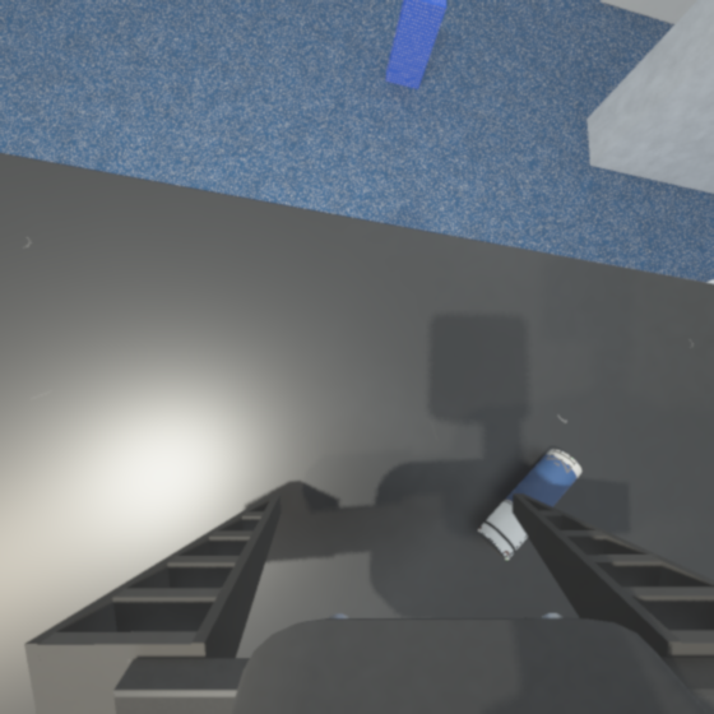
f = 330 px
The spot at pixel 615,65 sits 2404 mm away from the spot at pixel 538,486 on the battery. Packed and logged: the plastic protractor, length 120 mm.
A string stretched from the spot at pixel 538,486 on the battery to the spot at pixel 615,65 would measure 2404 mm.
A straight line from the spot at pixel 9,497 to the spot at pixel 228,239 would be 127 mm long.
